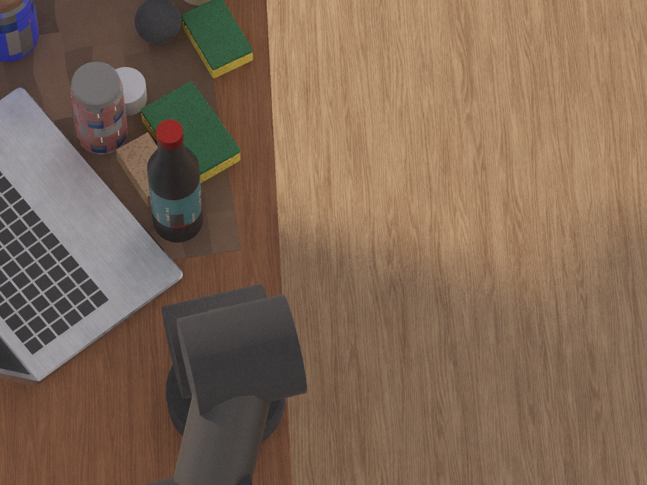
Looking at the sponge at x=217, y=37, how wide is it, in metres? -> about 0.06m
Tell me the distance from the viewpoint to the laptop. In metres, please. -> about 3.75m
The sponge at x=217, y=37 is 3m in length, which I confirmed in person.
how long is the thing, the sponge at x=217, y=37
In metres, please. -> 3m can't be right. It looks like about 0.09m.
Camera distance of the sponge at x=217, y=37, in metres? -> about 3.85m
